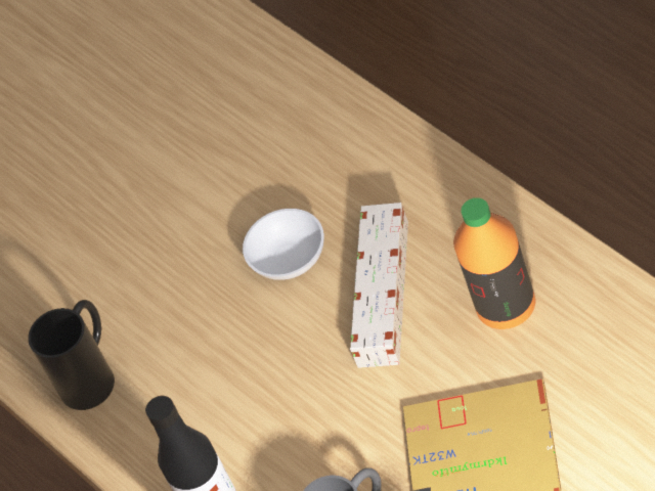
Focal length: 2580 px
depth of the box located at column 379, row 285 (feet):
9.5
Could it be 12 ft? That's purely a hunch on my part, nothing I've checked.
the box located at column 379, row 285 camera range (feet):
9.5
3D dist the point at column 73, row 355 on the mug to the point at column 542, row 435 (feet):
1.7
